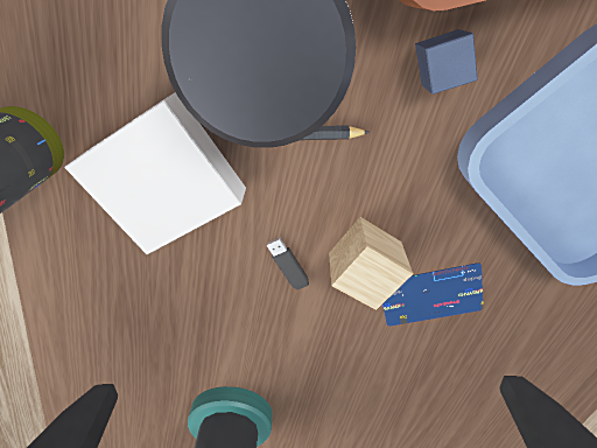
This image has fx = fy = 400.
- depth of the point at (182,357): 39.5 centimeters
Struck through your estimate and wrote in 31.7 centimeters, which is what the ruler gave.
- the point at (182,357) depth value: 31.7 centimeters
